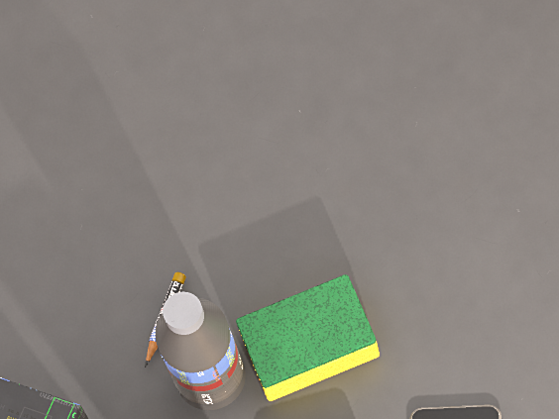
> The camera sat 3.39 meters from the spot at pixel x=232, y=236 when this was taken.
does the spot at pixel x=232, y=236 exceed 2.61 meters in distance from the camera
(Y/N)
Y
